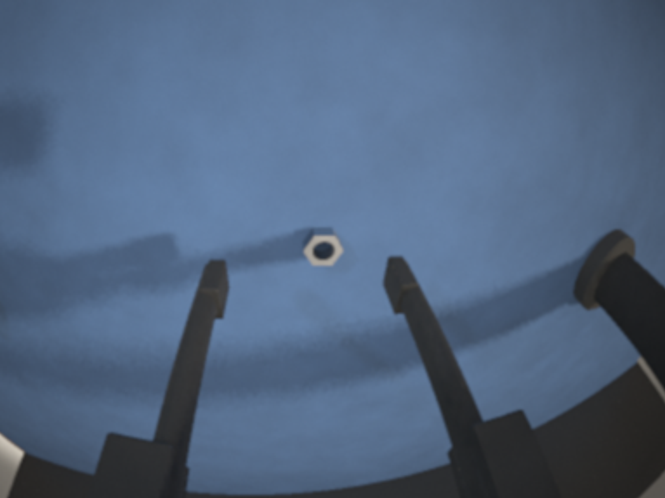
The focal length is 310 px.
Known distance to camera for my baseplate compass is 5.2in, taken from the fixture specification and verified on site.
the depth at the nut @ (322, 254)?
The nut @ (322, 254) sits 7.2in from the camera.
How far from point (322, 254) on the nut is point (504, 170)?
The Euclidean distance from point (322, 254) on the nut to point (504, 170) measures 5in.
